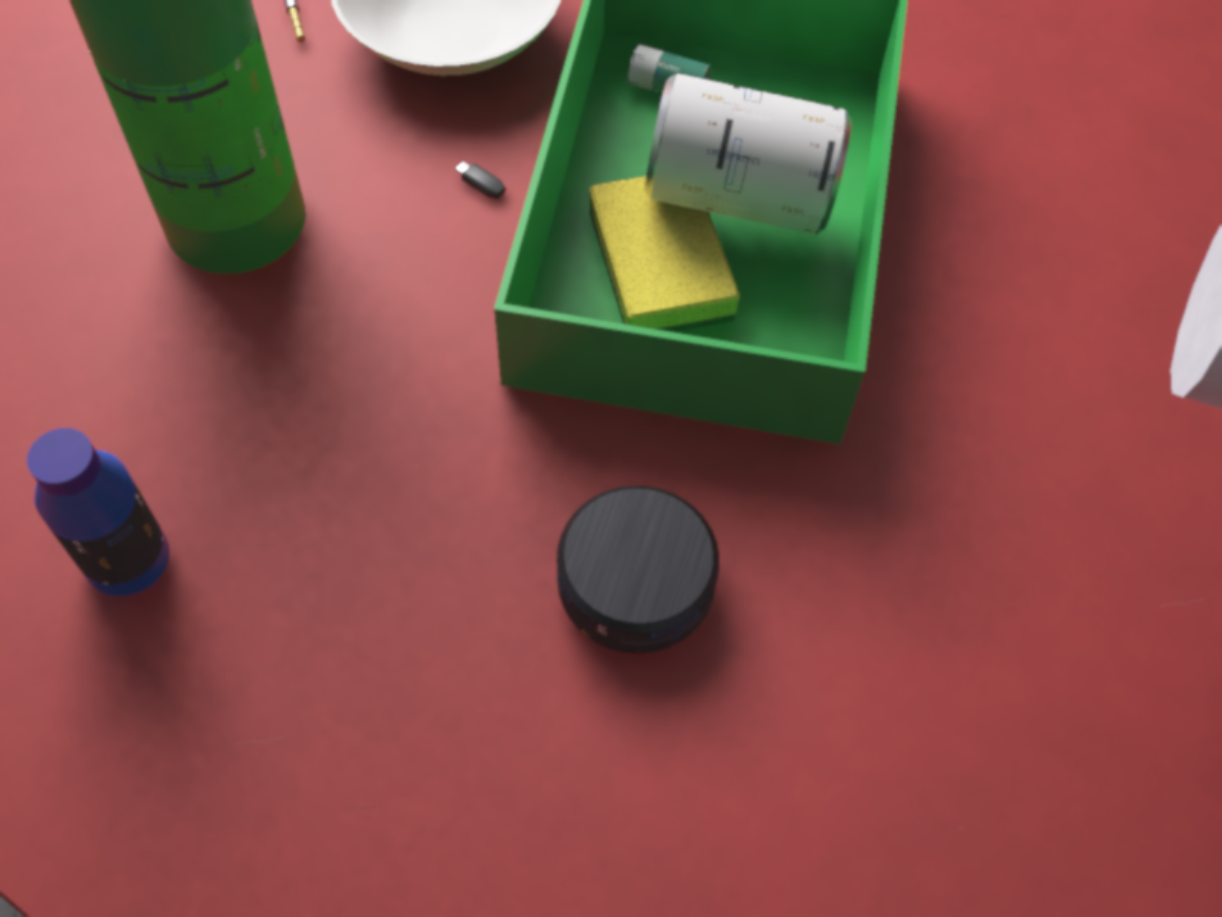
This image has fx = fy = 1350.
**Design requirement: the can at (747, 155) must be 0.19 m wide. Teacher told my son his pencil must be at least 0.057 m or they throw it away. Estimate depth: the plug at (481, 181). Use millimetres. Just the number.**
857

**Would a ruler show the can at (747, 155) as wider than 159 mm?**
No.

